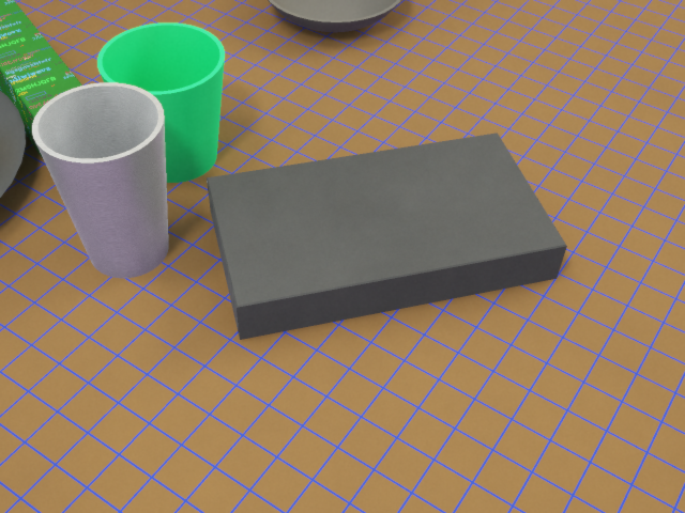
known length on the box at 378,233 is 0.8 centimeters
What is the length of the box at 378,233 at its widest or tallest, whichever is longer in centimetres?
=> About 19.5 centimeters, going by the photo. Is 0.8 centimeters a typo?
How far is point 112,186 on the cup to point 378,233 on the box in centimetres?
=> approx. 15.2 centimeters
